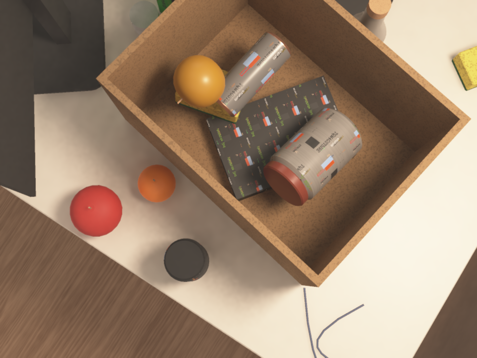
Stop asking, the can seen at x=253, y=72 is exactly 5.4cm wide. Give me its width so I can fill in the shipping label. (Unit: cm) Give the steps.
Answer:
Actual span ~ 5.4 cm (as stated)
So the width is 5.4 cm.
